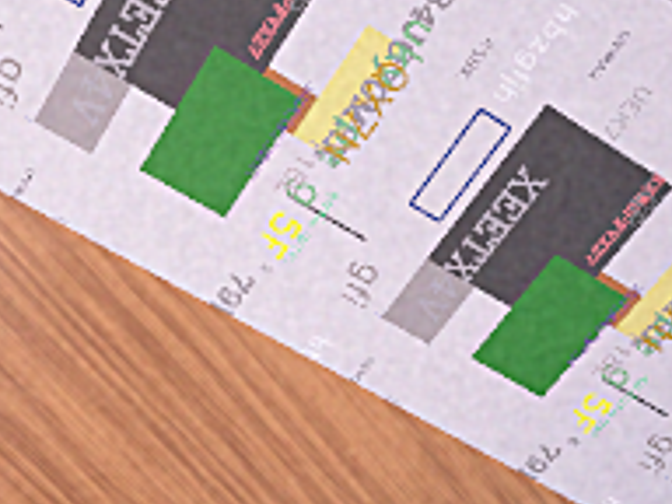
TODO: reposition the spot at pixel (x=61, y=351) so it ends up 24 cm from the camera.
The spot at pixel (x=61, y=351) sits 25 cm from the camera.
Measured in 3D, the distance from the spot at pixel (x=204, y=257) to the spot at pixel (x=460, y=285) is 5 cm.
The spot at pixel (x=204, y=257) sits 24 cm from the camera.
